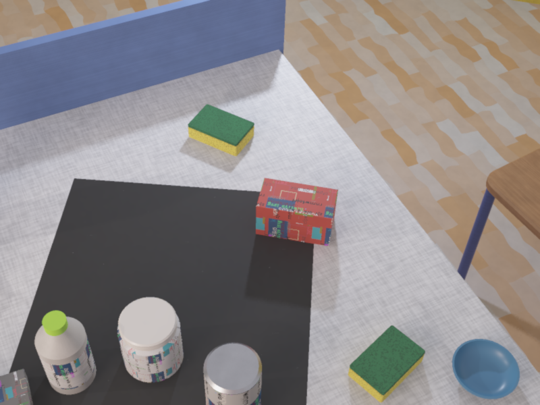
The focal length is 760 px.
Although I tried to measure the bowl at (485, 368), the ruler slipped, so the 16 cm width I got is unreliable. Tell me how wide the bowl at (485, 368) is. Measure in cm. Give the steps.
Depth ≈ 107.4 cm
Endpoints: (453, 369), (518, 369)
Apparent span = 518 - 453 = 65 px
True span = depth × apparent span / focal length = 107.4 × 65 / 760 = 9.2 cm
